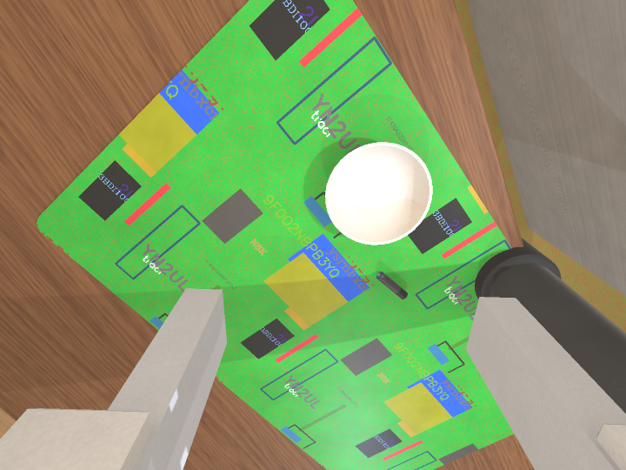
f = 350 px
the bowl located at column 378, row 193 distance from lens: 14.6 inches.
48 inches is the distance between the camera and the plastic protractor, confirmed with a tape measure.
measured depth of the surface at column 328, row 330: 17.7 inches.
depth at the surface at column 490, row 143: 13.9 inches.
